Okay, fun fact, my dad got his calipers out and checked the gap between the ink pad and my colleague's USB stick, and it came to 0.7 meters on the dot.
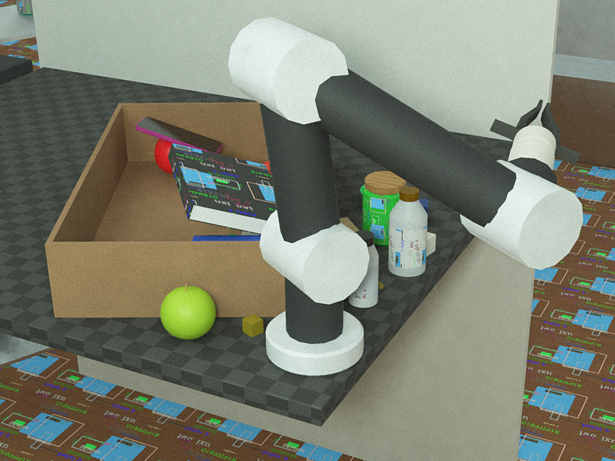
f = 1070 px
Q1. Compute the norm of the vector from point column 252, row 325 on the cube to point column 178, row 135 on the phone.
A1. Approximately 0.59 meters

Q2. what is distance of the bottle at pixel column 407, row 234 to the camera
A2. Approximately 1.63 meters

